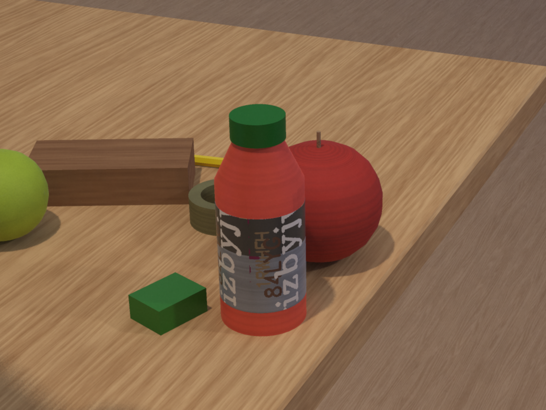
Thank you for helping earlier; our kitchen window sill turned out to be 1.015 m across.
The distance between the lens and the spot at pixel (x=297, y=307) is 0.647 m.
